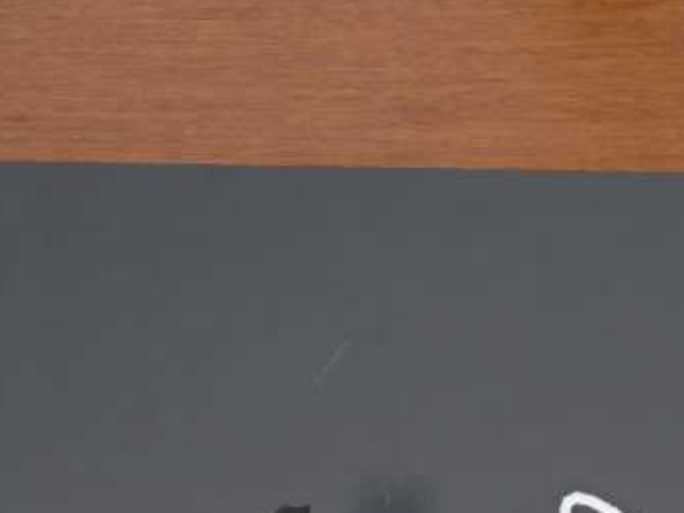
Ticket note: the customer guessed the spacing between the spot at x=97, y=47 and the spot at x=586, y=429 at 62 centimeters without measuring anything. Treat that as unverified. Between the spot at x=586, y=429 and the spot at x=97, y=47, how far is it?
211.6 centimeters
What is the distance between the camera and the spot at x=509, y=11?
Maybe 206.1 centimeters.
